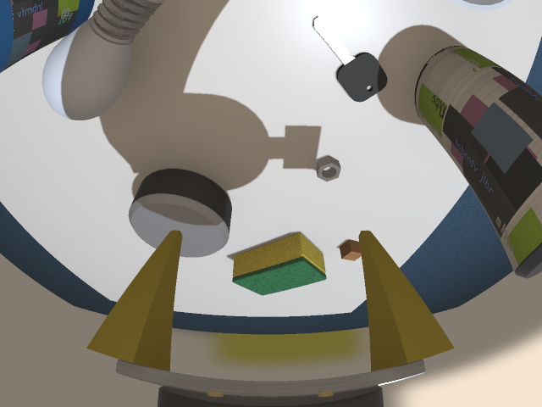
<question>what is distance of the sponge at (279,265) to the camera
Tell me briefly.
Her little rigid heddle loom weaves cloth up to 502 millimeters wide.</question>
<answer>The range from the camera to the sponge at (279,265) is 227 millimeters.</answer>
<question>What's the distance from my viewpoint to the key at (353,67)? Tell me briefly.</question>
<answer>The z-distance from the camera to the key at (353,67) is 112 millimeters.</answer>
